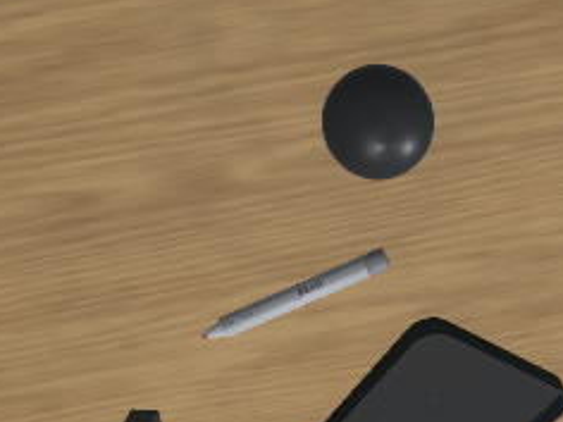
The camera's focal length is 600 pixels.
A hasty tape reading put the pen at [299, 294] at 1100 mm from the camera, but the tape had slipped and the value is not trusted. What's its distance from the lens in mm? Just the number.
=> 286
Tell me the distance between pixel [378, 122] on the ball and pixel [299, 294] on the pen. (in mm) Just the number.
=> 107
